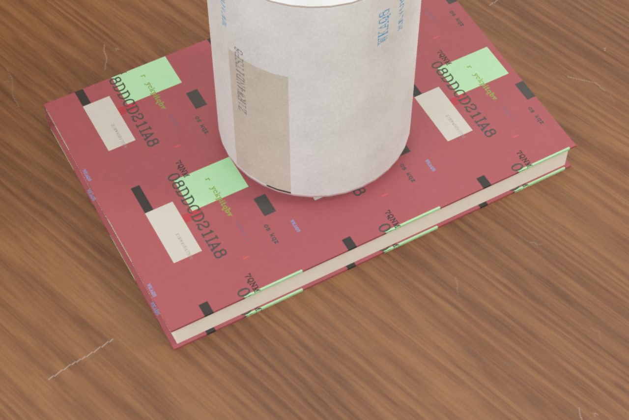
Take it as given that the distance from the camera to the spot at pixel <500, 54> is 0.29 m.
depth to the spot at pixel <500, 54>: 0.29 m
